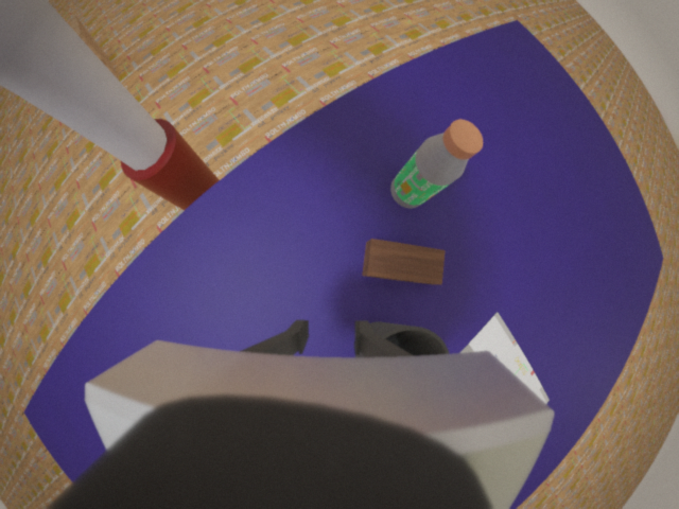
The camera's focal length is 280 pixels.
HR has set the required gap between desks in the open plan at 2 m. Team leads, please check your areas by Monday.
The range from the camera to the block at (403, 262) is 0.29 m.
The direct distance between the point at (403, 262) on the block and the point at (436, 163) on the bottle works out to 0.11 m.
